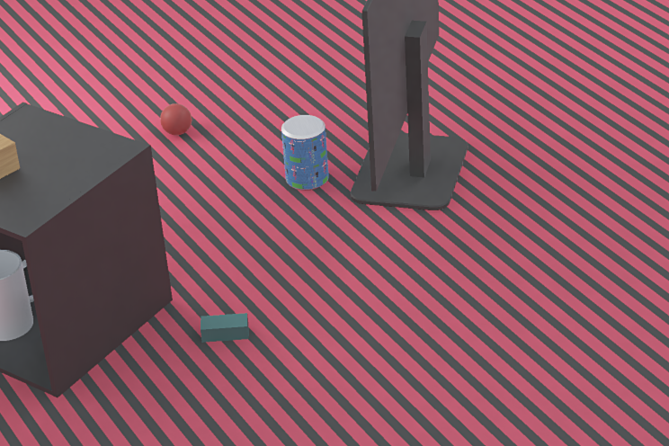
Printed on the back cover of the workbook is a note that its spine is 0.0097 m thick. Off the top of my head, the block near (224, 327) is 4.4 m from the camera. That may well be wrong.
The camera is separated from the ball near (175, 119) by 3 m.
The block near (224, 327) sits 2.5 m from the camera.
